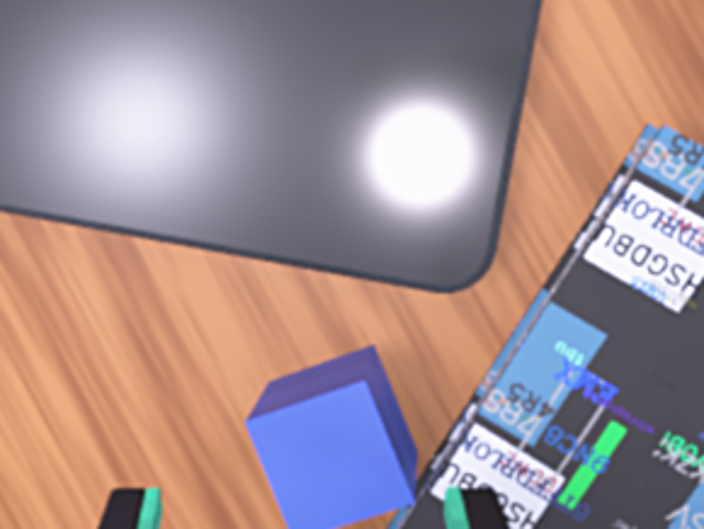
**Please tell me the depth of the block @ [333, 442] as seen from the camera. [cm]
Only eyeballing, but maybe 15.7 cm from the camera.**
15.4 cm

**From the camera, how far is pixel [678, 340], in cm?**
15.7 cm

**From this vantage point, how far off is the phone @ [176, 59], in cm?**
15.9 cm

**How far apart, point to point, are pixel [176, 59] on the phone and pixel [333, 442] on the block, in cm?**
7.6 cm

